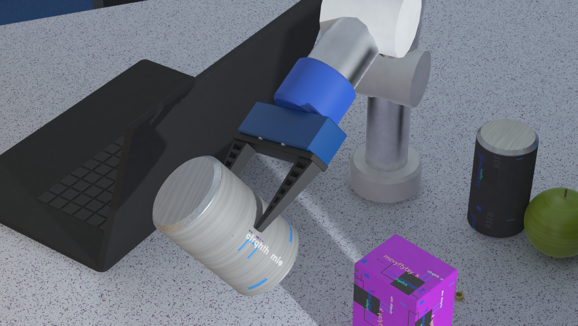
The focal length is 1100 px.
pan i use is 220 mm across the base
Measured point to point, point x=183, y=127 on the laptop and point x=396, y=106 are 244 mm apart.
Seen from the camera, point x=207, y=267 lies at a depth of 913 mm.
